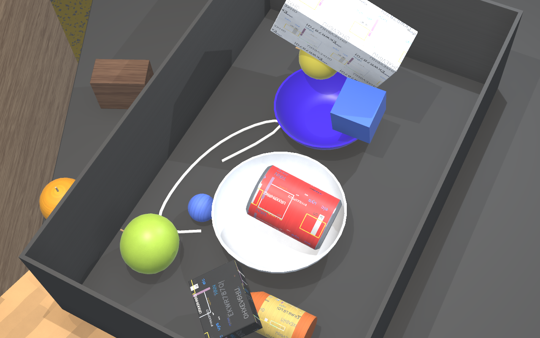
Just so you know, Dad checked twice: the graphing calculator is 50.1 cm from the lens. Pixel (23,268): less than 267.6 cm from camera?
Yes.

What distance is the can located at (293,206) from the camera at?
The distance between the lens and the can located at (293,206) is 95.5 cm.

